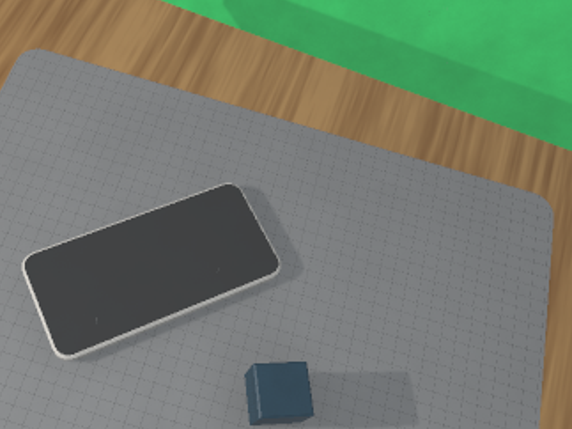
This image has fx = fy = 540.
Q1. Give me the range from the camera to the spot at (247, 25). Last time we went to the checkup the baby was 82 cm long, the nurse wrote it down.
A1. Approx. 77.3 cm

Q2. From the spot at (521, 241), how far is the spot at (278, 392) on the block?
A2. Approx. 22 cm

